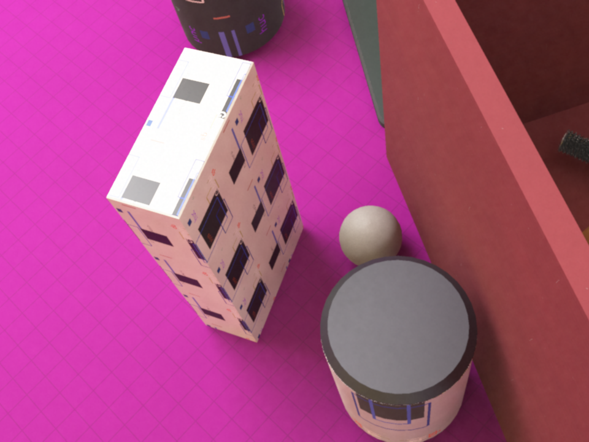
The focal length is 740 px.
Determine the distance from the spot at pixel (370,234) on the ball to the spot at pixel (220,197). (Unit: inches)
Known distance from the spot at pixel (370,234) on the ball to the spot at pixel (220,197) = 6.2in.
6.2in
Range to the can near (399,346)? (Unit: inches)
16.3in
